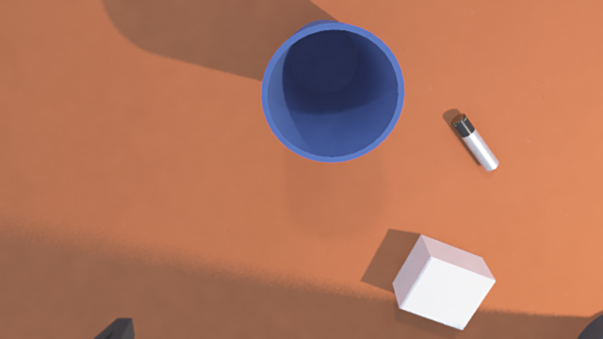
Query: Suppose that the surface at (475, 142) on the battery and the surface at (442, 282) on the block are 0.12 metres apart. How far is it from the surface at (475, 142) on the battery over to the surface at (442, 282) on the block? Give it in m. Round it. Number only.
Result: 0.12
